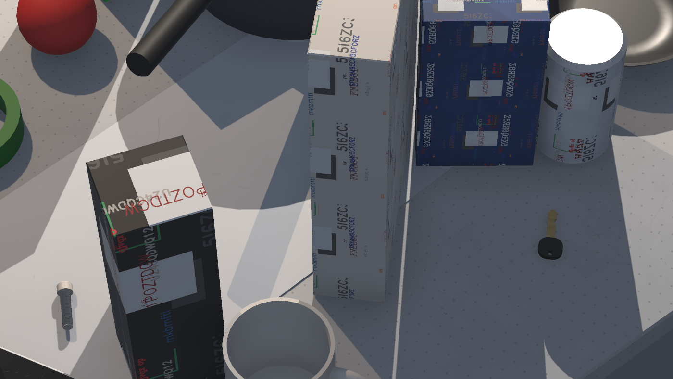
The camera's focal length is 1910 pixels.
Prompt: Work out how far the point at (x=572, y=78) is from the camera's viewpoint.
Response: 1.46 meters.

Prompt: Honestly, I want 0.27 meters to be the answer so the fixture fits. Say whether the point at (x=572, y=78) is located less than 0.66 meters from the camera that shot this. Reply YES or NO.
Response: NO.

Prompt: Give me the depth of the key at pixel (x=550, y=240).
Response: 1.5 meters.

